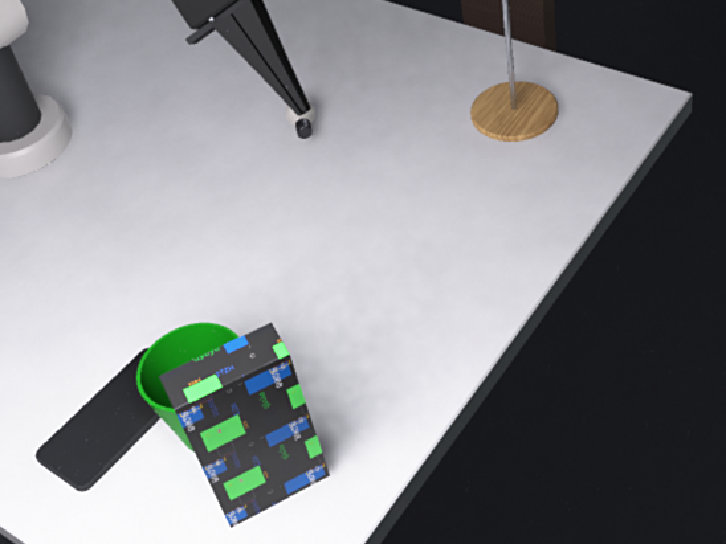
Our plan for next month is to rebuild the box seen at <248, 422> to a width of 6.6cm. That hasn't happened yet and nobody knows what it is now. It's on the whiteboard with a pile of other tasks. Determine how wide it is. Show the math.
Distance ≈ 85.0 cm
Opposite edges: (195, 451), (304, 399)
Size in the image = √((304 − 195)² + (451 − 399)²) = 121 px
Focal length ≈ 1130 px
Actual size = distance × size in the image ÷ focal length = 85.0 × 121 ÷ 1130 = 9.1 cm
